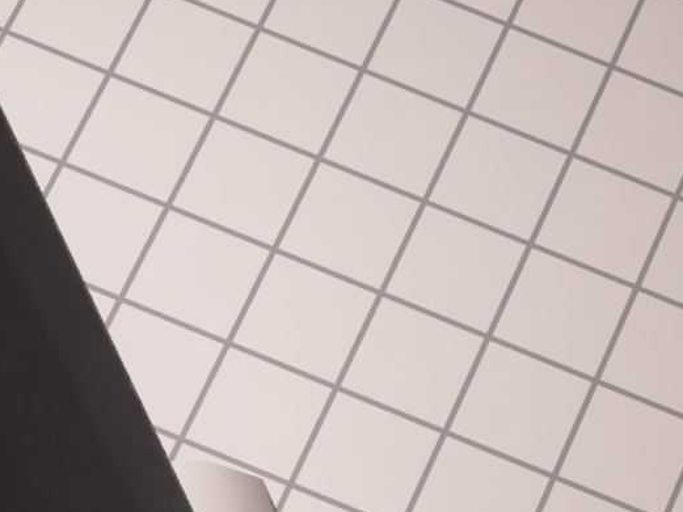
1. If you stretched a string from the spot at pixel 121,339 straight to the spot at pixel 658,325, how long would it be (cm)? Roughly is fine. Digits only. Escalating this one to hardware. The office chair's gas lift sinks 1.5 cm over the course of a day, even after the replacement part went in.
16
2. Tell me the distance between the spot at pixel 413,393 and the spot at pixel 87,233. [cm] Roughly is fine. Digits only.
11
